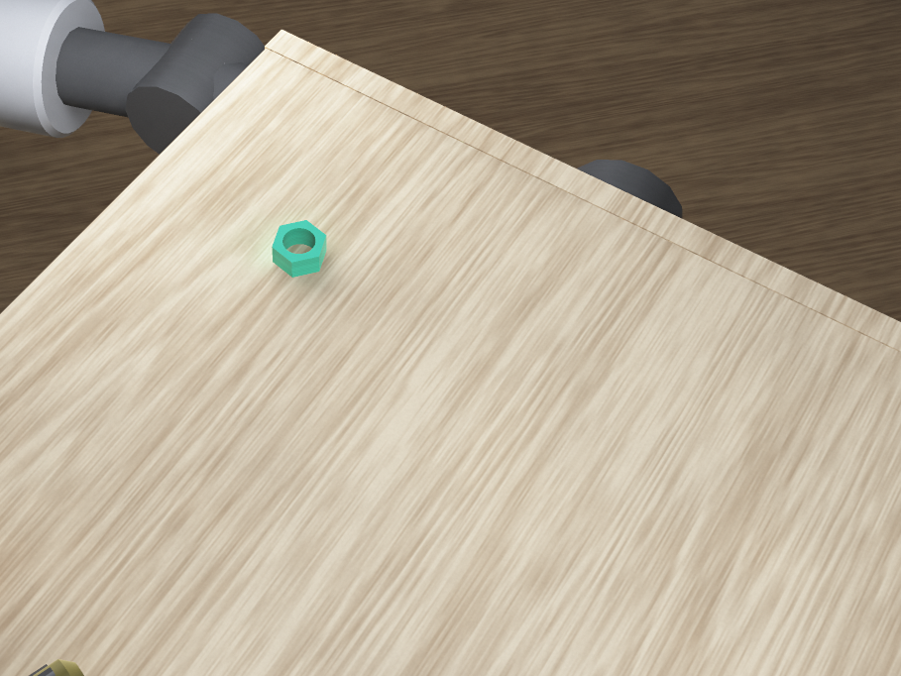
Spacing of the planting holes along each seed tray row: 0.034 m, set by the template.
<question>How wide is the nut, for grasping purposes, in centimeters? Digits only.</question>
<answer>1.4</answer>
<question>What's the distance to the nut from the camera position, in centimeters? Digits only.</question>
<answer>38.4</answer>
